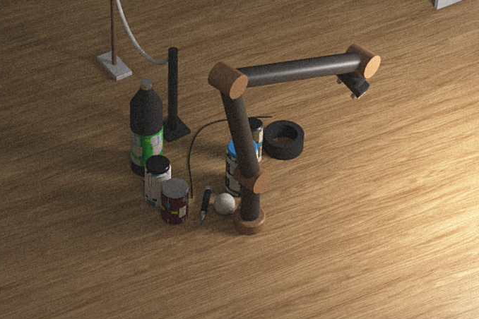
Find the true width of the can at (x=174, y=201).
0.07 metres

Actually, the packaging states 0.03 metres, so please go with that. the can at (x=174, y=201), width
0.03 metres

